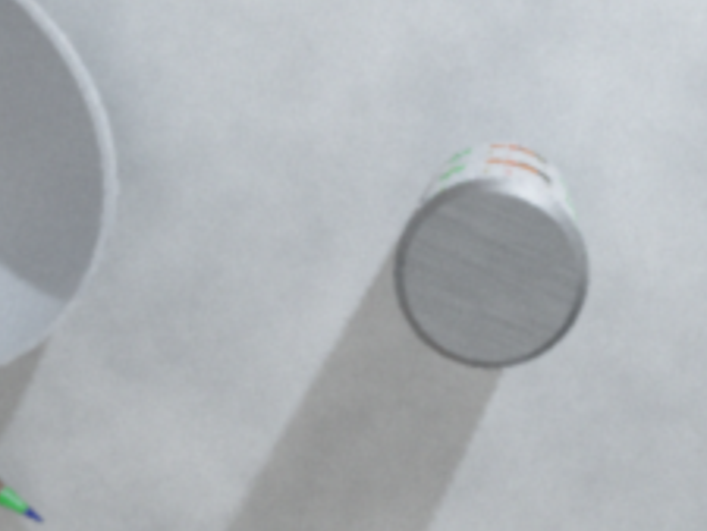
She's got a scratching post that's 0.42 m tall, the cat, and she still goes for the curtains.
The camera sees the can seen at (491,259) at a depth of 0.337 m.
